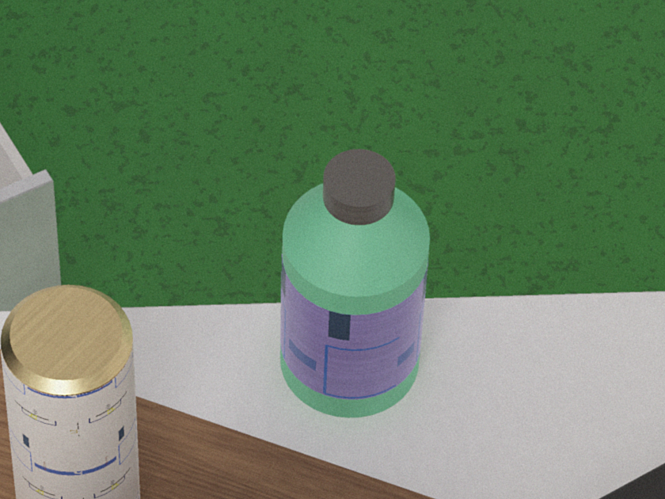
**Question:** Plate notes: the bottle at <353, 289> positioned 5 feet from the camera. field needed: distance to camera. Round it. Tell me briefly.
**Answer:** The depth of the bottle at <353, 289> is 5 feet.

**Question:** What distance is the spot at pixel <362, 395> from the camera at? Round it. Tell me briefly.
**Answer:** Along the camera's viewing axis, the spot at pixel <362, 395> is 5 feet out.

